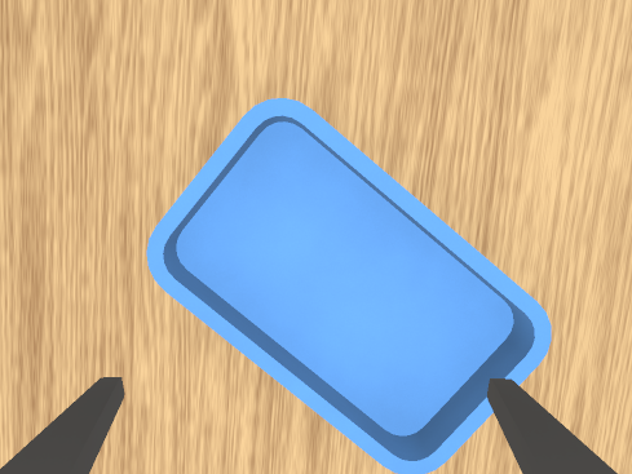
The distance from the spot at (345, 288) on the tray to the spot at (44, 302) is 154mm.
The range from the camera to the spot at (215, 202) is 255mm.
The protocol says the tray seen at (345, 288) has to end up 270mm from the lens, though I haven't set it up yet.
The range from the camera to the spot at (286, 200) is 256mm.
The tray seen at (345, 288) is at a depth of 261mm.
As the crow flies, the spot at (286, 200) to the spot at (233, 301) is 57mm.
